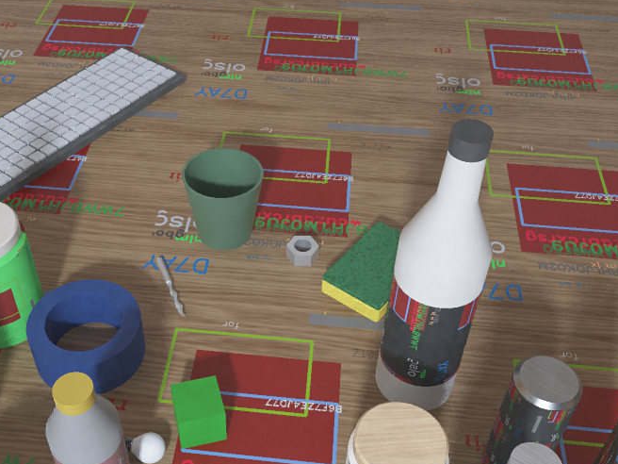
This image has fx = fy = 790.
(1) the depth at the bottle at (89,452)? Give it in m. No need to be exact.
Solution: 0.58 m
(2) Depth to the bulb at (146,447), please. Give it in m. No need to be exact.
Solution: 0.69 m
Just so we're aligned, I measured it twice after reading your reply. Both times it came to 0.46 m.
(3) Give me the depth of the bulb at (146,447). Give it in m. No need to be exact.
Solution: 0.46 m
